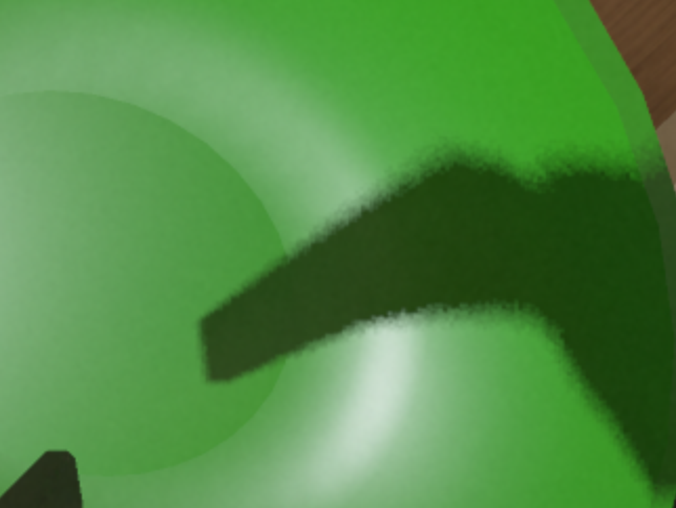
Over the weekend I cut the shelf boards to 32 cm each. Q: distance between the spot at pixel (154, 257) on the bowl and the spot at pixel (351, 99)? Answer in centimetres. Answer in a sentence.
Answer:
It comes to 4.5 cm.
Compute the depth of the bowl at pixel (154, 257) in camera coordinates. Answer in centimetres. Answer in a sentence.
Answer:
It's about 14.6 cm away.
